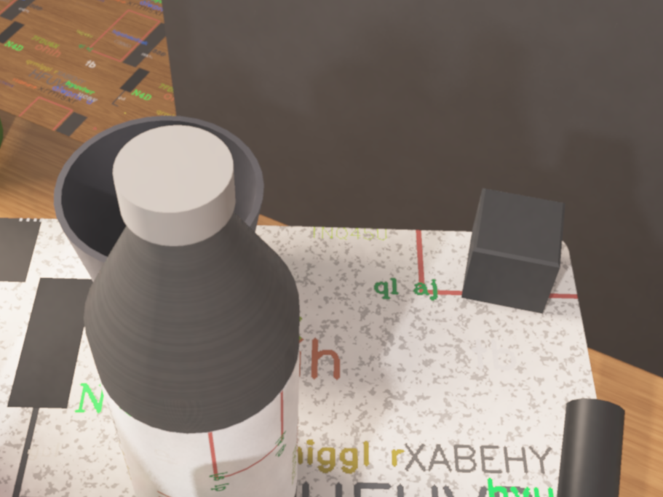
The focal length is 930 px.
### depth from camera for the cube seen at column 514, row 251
The depth is 0.429 m.

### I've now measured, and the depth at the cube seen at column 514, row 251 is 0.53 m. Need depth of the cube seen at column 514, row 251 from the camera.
Based on your figure, 0.53 m.

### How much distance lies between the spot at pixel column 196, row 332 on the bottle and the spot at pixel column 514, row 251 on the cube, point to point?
Straight line: 0.265 m.

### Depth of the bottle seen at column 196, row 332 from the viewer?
Depth: 0.313 m.

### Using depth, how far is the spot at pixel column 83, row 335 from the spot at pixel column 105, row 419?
It comes to 0.058 m.

